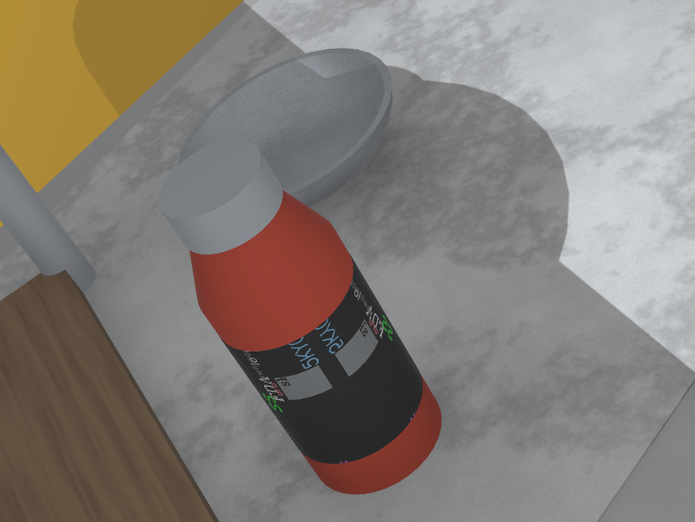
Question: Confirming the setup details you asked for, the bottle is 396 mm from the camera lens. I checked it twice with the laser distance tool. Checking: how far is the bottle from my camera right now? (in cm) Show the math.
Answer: Depth ~ 39.6 cm (as stated)
There's nothing to calculate: the depth is 39.6 cm.
